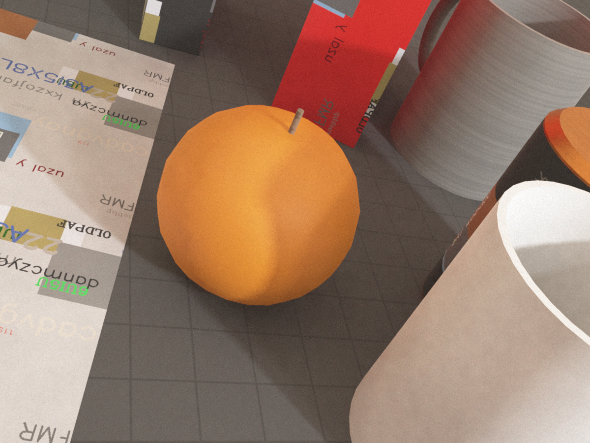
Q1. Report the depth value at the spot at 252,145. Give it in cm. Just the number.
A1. 23.1

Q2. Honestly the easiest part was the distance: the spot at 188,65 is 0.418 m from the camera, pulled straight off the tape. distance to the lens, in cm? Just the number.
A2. 41.8

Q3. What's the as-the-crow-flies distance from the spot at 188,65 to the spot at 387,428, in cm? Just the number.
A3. 27.4

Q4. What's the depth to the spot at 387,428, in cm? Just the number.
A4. 23.5

